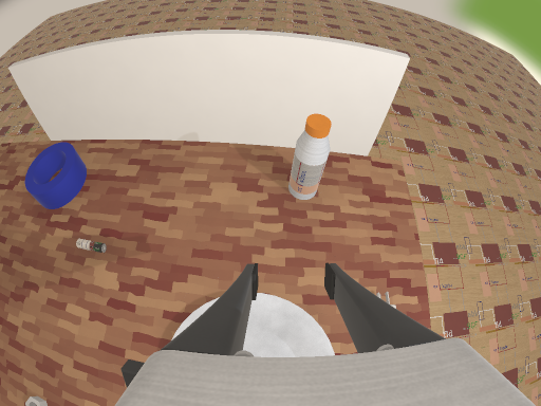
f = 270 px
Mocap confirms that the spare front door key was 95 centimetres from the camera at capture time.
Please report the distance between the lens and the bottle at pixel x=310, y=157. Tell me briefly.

Its depth is about 33.2 centimetres.

